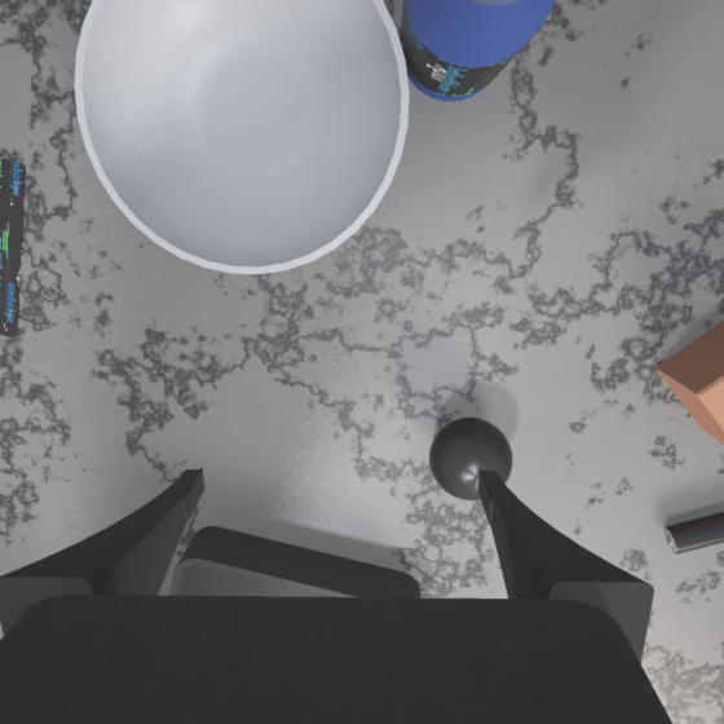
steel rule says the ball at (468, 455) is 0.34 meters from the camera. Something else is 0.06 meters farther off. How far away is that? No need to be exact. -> 0.4 meters
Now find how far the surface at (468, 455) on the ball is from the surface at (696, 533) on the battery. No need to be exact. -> approx. 0.17 meters
